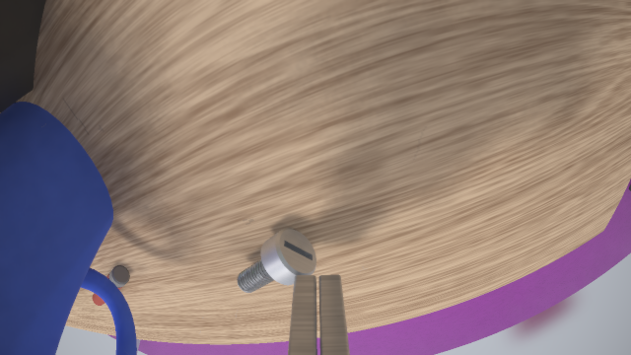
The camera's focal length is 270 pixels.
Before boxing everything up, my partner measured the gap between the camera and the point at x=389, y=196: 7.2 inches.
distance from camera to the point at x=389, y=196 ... 7.2 inches
